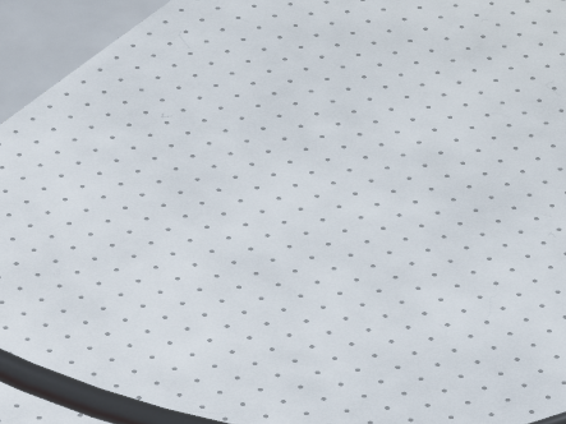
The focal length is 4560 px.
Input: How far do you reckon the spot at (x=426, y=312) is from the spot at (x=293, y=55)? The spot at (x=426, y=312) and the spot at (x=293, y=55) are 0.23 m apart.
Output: 0.23 m
